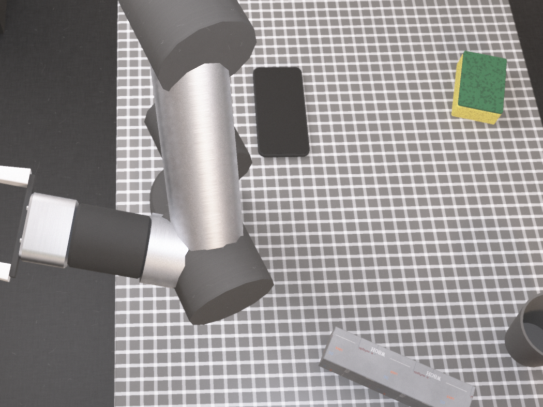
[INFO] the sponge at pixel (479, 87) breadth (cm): 7.2
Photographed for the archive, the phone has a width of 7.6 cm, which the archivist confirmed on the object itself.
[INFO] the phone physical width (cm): 7.6
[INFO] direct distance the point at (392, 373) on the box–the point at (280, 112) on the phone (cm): 42.2
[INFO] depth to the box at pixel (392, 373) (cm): 95.6
